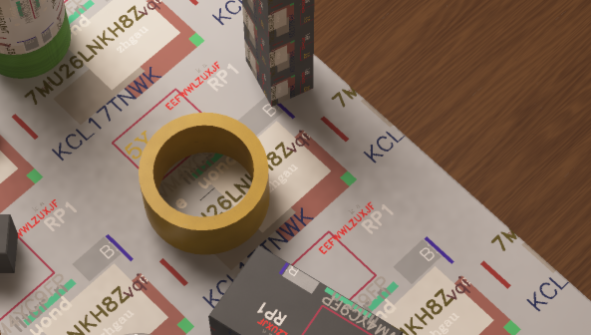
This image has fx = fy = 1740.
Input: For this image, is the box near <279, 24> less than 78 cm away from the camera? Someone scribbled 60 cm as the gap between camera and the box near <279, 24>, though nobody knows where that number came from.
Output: Nope
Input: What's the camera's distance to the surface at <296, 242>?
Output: 133 cm
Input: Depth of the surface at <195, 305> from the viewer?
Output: 131 cm
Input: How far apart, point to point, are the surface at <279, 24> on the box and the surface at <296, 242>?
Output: 17 cm
